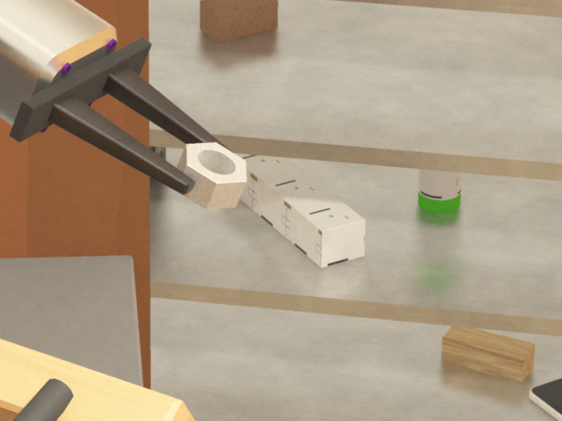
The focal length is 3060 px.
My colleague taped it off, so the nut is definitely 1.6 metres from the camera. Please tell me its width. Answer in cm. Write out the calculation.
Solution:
Depth ≈ 160.0 cm (from the question)
Endpoints: (179, 162), (242, 189)
Size in pixels = √((242 - 179)² + (189 - 162)²) = 69 px
True size = depth · size in pixels / focal length = 160.0 · 69 / 3060 = 3.6 cm
